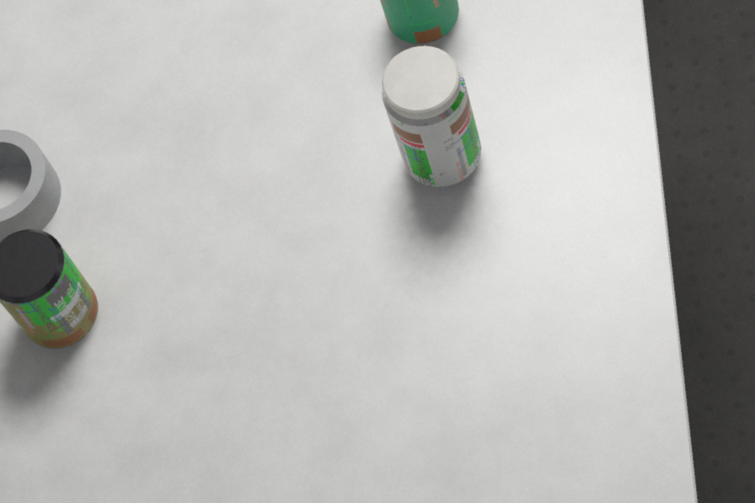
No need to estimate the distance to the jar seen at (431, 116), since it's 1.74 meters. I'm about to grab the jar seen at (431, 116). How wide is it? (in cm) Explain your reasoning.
Depth = 174.0 cm (from the question)
Endpoints: (393, 129), (470, 103)
Size in the image = √((470 - 393)² + (129 - 103)²) = 81 px
Focal length ≈ 1920 px
True size = depth · size in the image / focal length = 174.0 · 81 / 1920 = 7.3 cm
